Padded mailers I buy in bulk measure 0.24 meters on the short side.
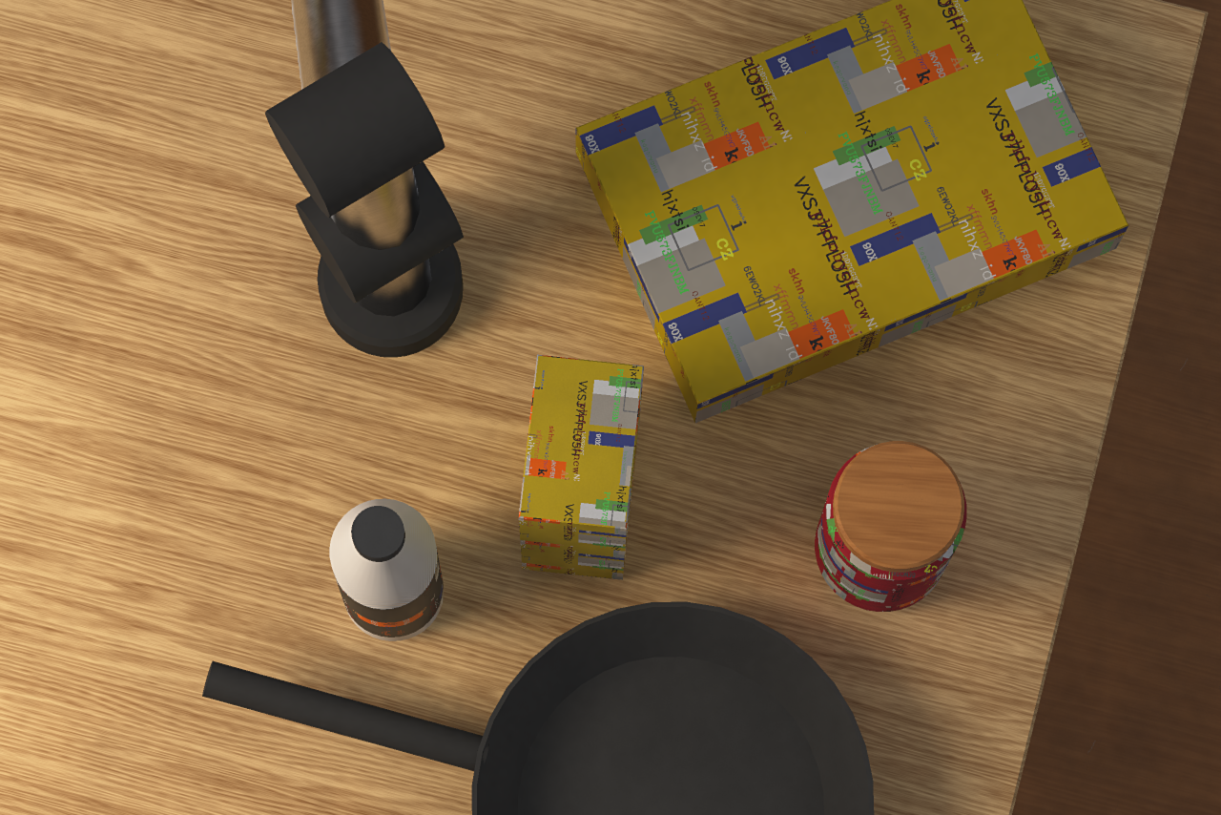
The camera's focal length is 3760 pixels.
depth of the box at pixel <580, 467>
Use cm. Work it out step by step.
Physical span ≈ 6.3 cm
Edges: (524, 461), (633, 473)
Span in the image = √((633 − 524)² + (473 − 461)²) = 110 px
Depth = focal length × physical span / span in the image = 3760 × 6.3 / 110 = 215.3 cm
